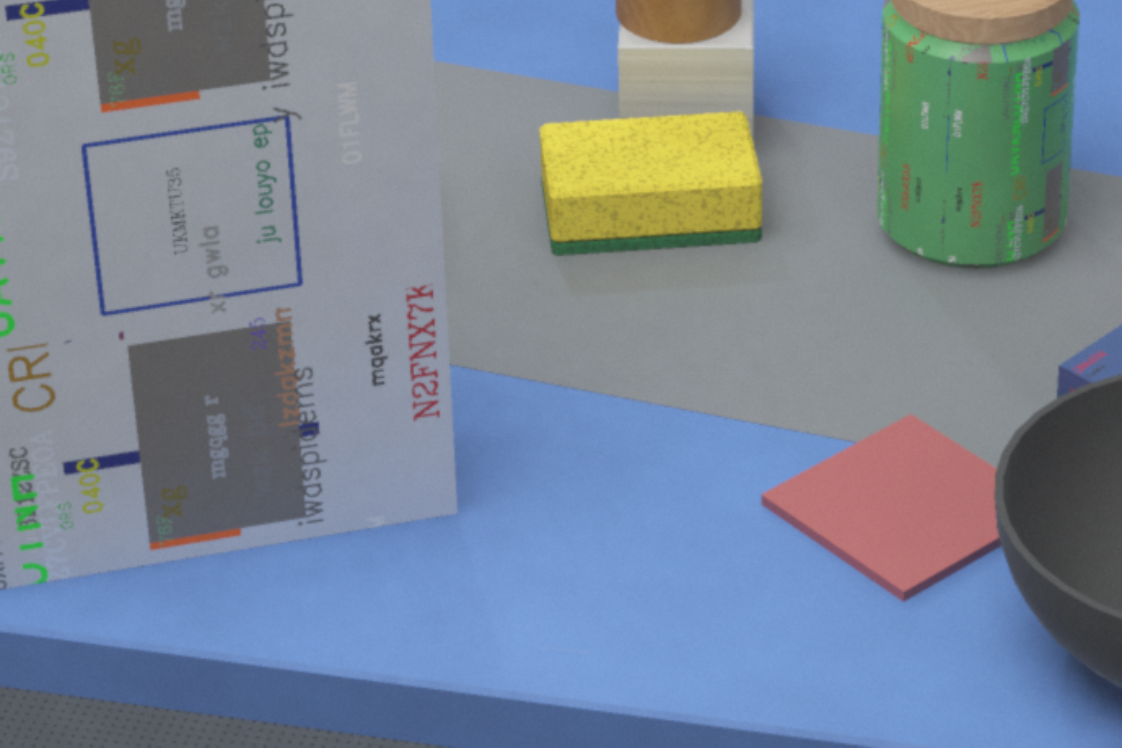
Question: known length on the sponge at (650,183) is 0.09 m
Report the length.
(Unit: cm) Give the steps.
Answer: Physical size ≈ 9.0 cm (your figure)
Answer: 9.0 cm
